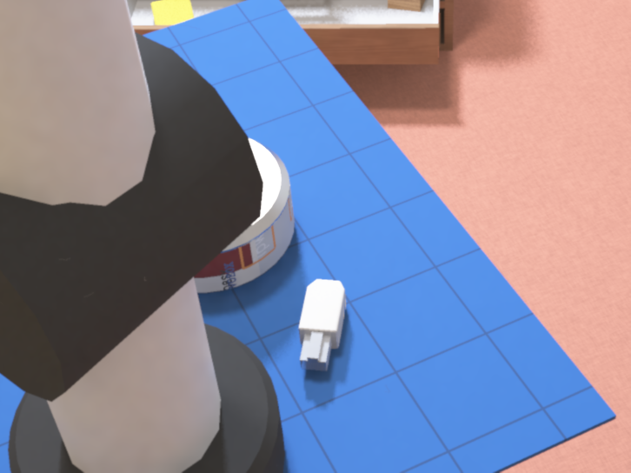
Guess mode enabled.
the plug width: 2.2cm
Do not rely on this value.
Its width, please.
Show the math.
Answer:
Distance ≈ 51.1 cm
Edges: (300, 321), (341, 328)
Size in the image = √((341 − 300)² + (328 − 321)²) = 42 px
Focal length ≈ 1140 px
Real size = distance × size in the image ÷ focal length = 51.1 × 42 ÷ 1140 = 1.9 cm
